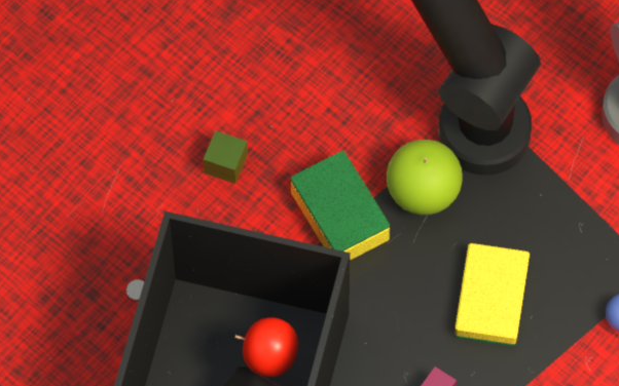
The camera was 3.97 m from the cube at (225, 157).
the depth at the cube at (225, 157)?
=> 3.97 m
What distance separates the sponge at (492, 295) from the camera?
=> 3.91 m
